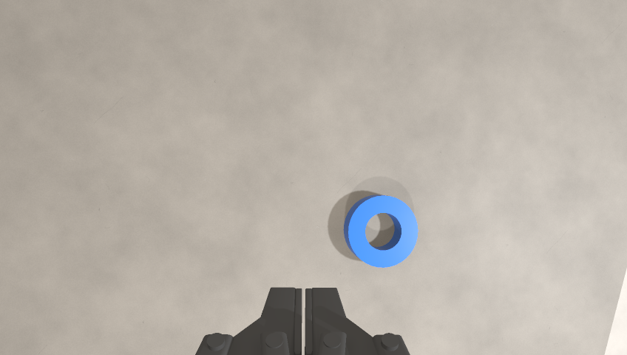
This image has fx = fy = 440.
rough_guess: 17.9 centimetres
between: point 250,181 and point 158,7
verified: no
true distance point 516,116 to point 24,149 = 42.7 centimetres
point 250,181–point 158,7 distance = 16.3 centimetres
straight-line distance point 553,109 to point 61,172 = 43.9 centimetres
